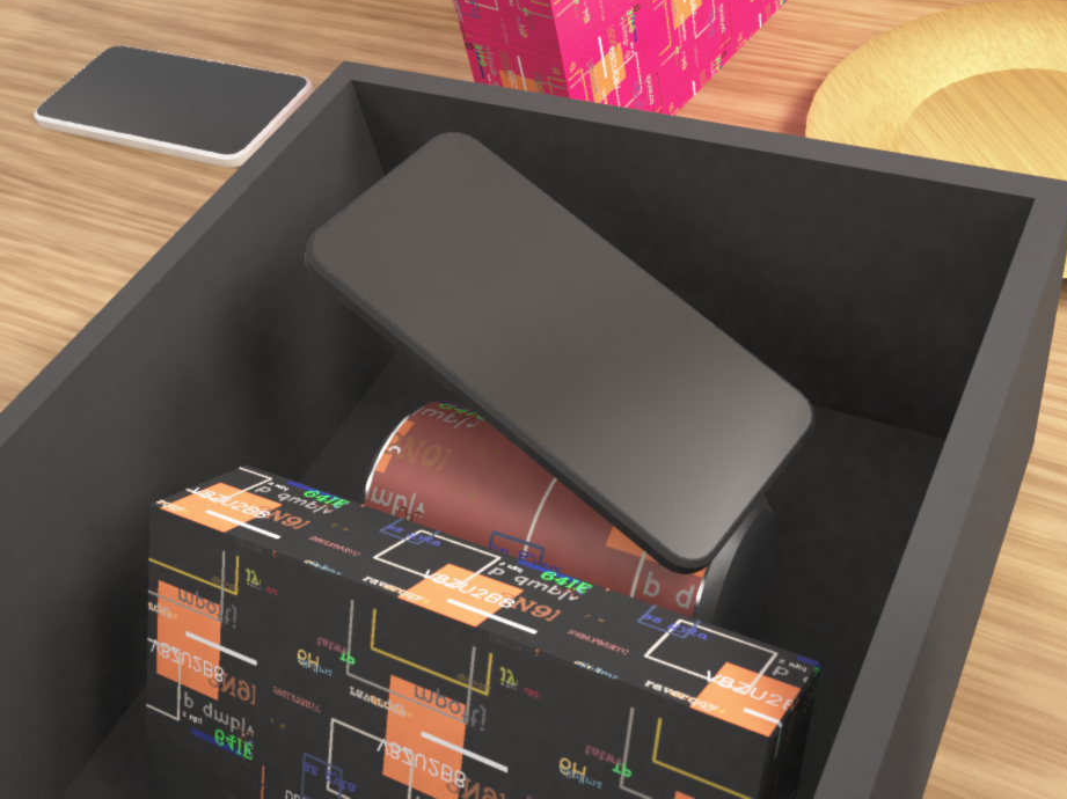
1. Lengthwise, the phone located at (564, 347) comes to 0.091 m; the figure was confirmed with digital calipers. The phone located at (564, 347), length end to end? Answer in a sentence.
The span of the phone located at (564, 347) along its longest direction is 0.091 m.
